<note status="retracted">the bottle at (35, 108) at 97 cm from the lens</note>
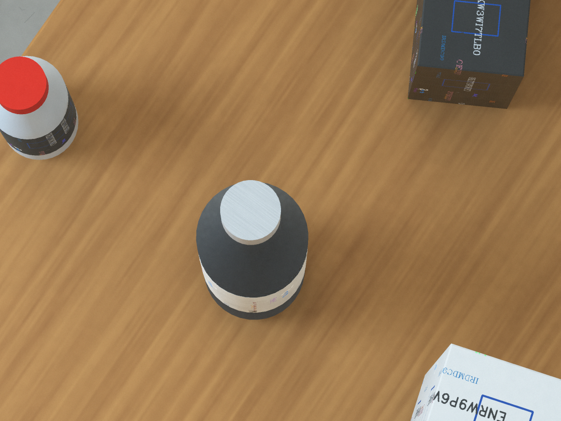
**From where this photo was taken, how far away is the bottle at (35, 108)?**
roughly 124.4 cm

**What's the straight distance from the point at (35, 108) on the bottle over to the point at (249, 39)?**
roughly 16.8 cm

